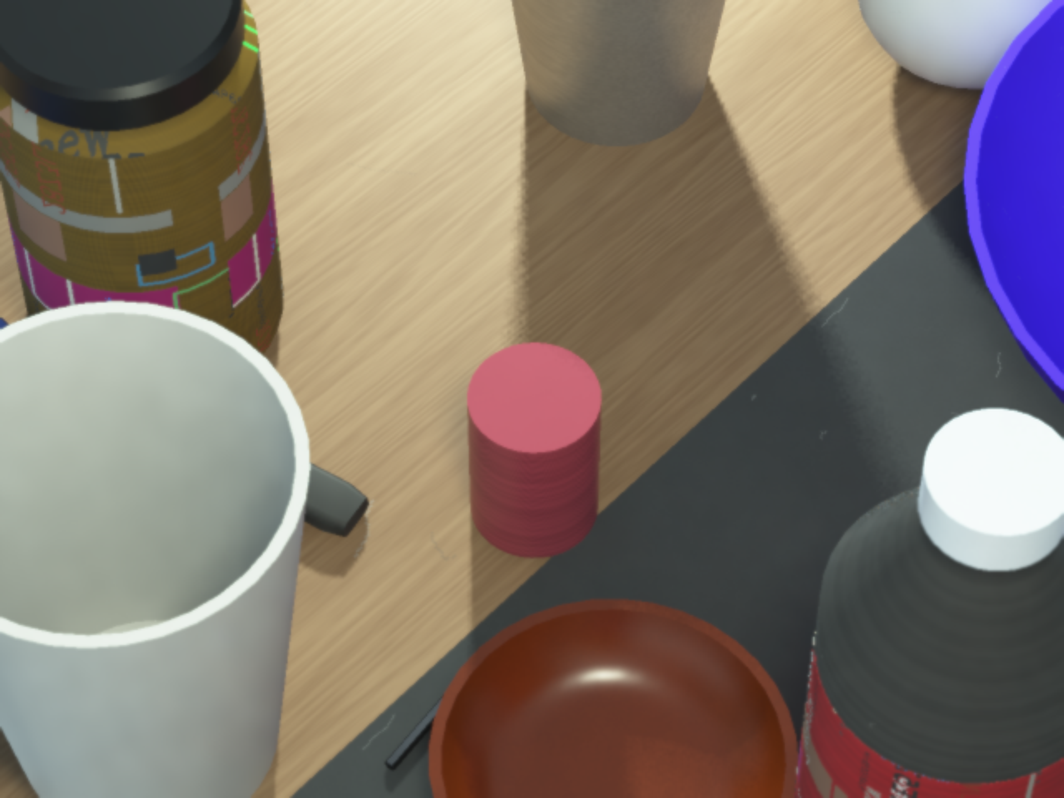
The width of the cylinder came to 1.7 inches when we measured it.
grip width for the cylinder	1.7 inches.
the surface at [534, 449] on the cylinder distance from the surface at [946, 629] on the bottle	8.8 inches.
